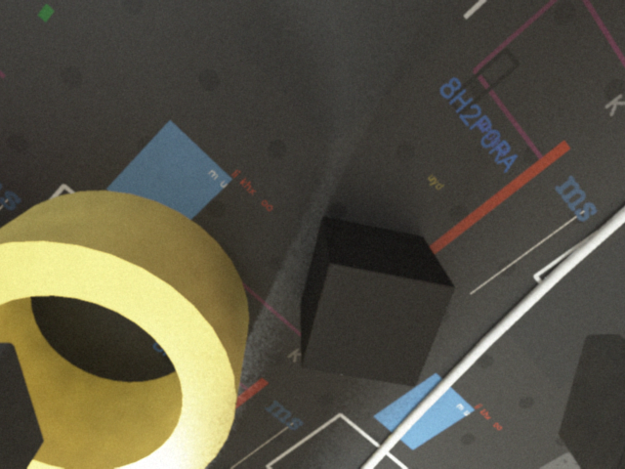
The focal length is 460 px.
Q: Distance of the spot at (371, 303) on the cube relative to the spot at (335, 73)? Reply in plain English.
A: The Euclidean distance from the spot at (371, 303) on the cube to the spot at (335, 73) measures 81 mm.
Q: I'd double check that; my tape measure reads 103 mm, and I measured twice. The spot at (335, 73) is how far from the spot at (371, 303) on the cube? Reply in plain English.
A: Straight-line distance, the spot at (371, 303) on the cube to the spot at (335, 73): 103 mm.
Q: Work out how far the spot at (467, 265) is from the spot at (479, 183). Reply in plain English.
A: Measured point to point, the spot at (467, 265) and the spot at (479, 183) are 45 mm apart.
